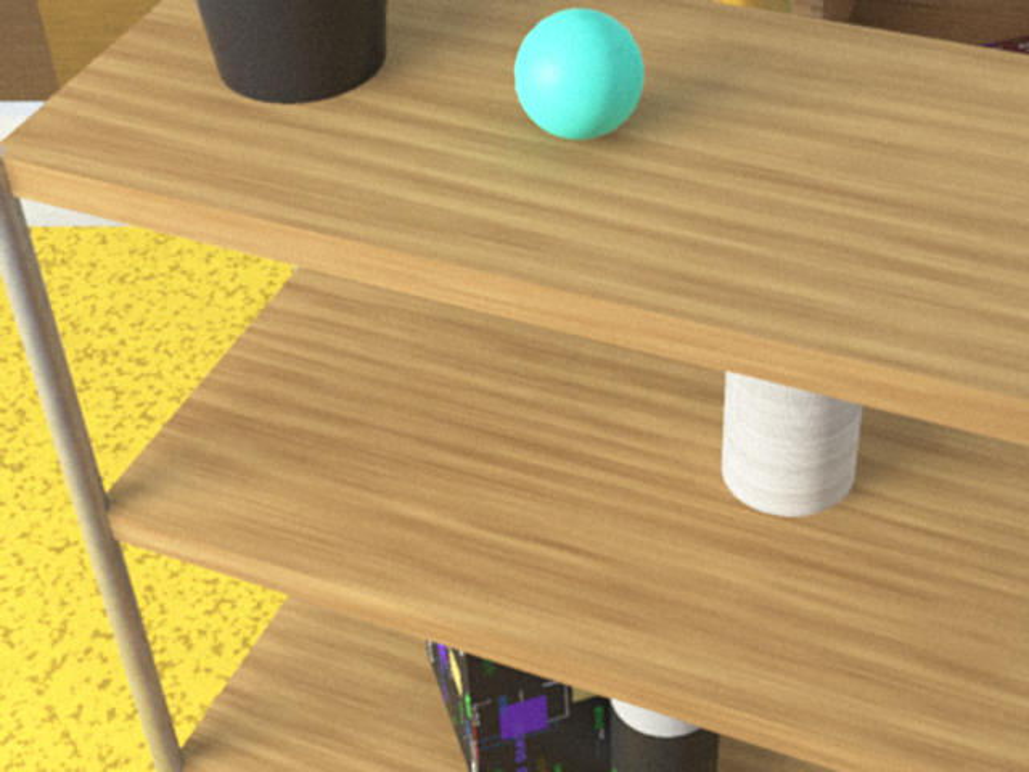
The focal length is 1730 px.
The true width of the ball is 39 millimeters.
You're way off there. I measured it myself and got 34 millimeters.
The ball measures 34 millimeters across.
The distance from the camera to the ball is 454 millimeters.
